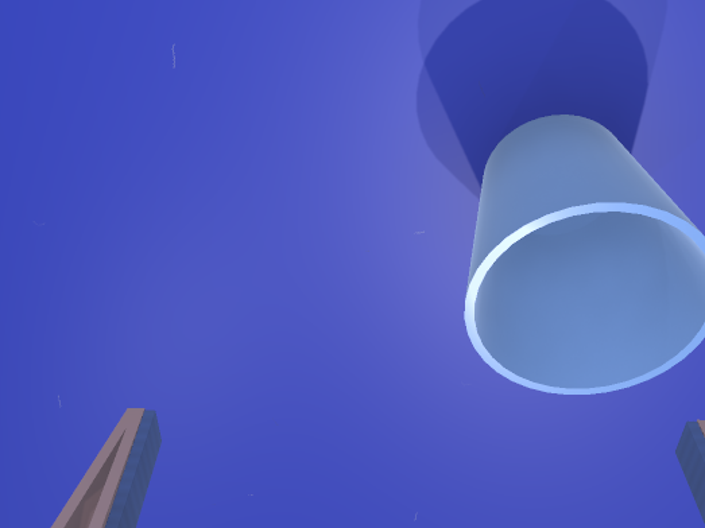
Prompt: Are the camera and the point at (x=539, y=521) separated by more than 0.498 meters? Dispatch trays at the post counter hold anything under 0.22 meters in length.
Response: No

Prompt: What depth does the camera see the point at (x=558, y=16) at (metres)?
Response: Looks like 0.251 meters.

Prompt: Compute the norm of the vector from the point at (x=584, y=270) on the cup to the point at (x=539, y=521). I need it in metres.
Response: approx 0.203 meters

